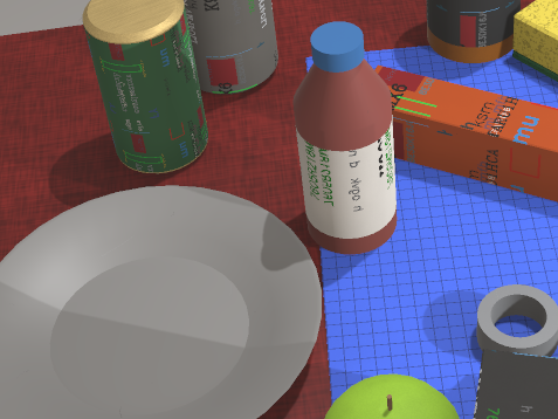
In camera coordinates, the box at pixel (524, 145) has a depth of 0.8 meters.
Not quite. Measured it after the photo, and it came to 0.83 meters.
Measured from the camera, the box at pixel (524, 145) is 0.83 meters away.
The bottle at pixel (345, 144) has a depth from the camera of 0.767 meters.
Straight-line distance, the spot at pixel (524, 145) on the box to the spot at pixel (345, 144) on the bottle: 0.136 meters.
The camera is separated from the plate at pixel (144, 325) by 0.808 meters.
